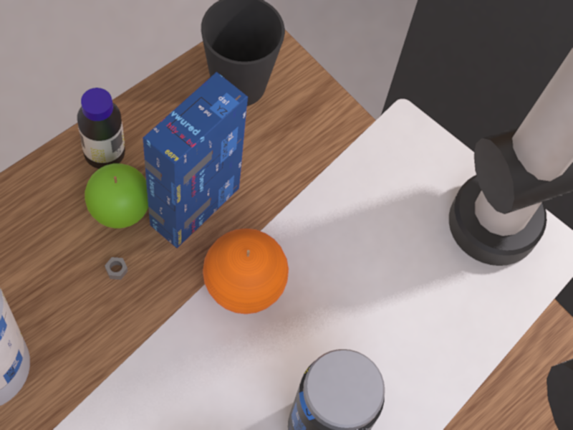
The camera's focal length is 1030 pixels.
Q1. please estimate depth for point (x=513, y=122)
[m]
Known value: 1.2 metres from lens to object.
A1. 1.2 metres.

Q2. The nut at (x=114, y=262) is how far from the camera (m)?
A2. 0.795 metres.

